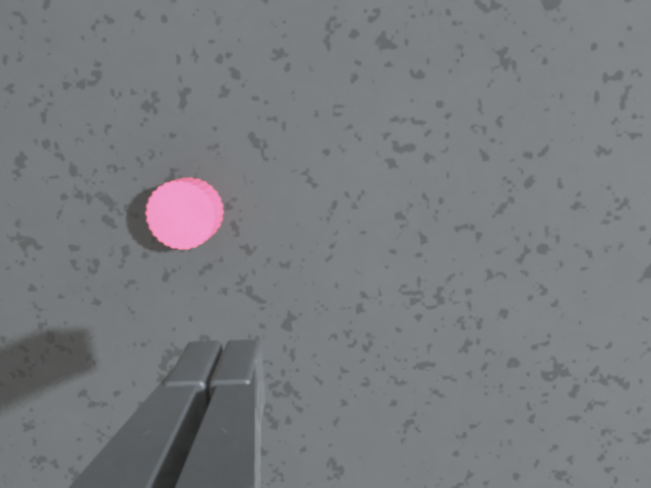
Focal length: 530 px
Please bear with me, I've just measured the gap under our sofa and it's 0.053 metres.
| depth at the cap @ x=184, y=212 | 0.214 metres |
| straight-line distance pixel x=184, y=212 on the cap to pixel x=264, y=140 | 0.044 metres |
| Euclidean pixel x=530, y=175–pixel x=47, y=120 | 0.201 metres |
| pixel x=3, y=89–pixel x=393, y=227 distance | 0.17 metres |
